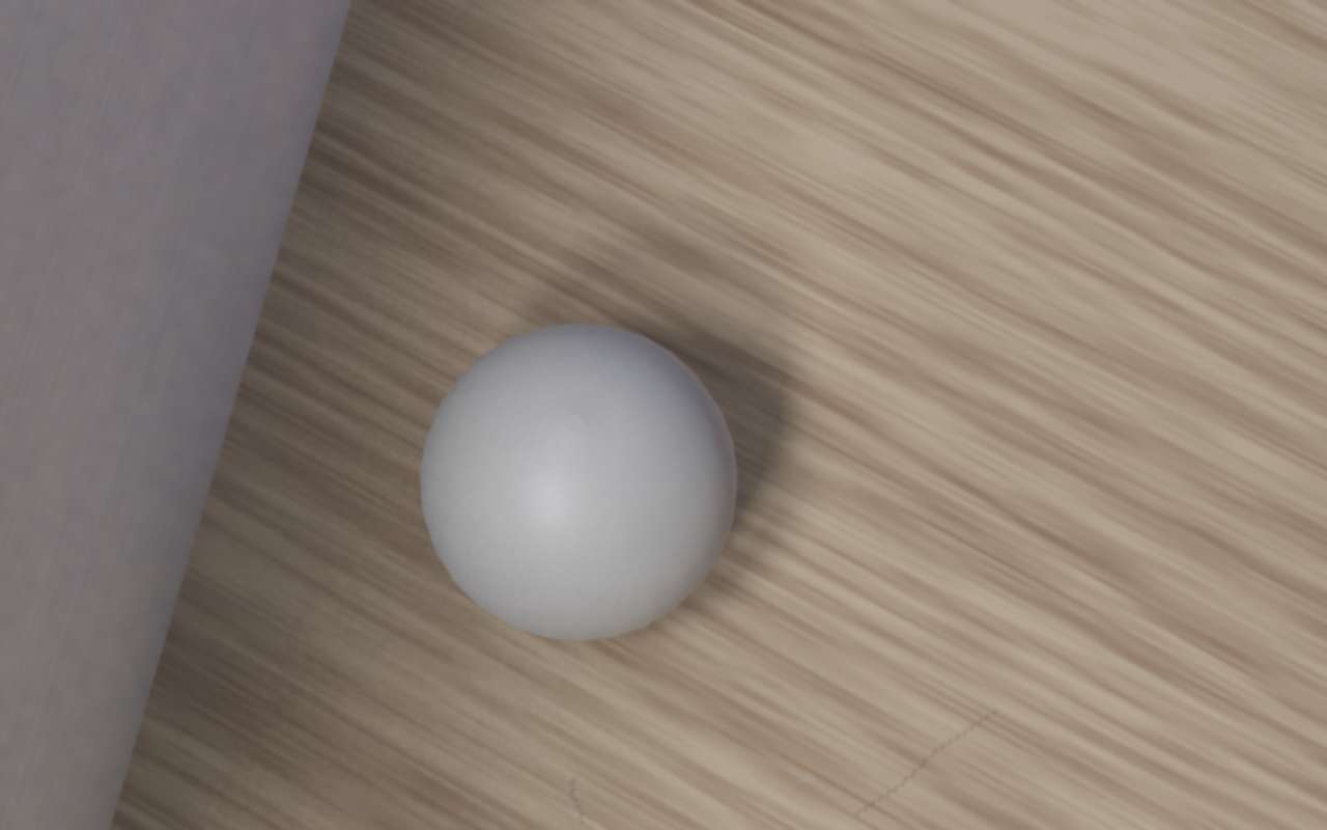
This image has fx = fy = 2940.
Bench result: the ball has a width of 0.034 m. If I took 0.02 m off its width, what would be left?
That would be 0.014 m.
